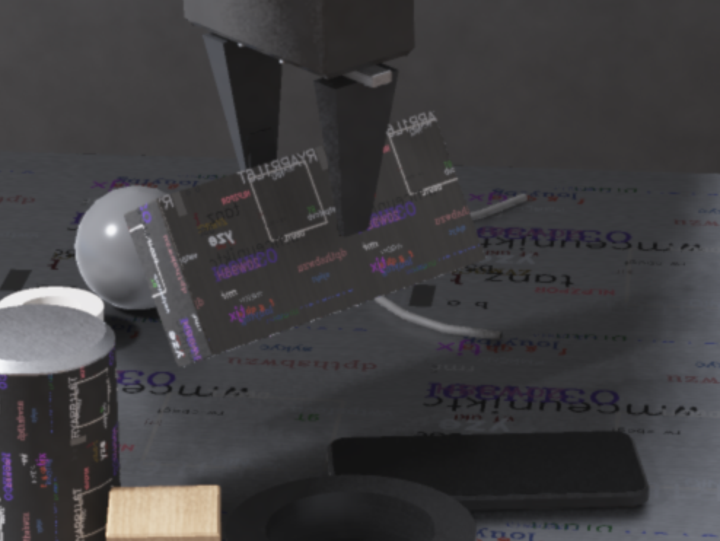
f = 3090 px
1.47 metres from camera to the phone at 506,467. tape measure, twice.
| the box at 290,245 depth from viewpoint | 1.52 metres. |
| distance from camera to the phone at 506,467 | 1.47 metres. |
